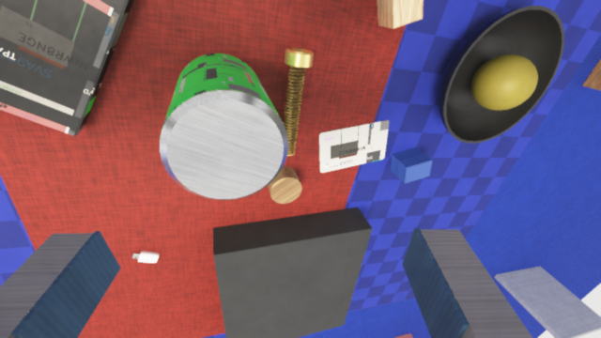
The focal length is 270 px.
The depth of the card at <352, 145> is 0.318 metres.
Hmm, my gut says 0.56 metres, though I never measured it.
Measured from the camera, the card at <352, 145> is 0.318 metres away.
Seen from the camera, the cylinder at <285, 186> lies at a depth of 0.294 metres.
